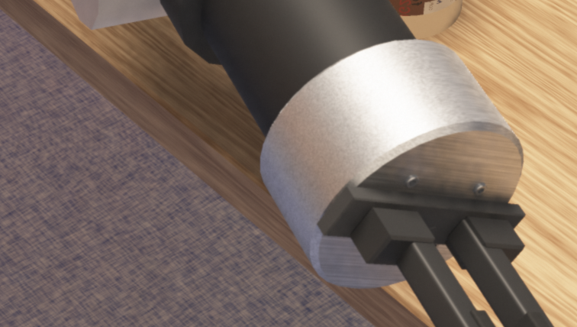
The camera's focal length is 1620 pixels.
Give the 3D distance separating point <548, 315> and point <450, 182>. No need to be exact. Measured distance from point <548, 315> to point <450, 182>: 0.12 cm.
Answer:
It looks closer to 15 cm, so I'd double-check that 0.12 cm.
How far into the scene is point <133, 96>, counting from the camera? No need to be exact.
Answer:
78 cm
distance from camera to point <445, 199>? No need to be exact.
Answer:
54 cm
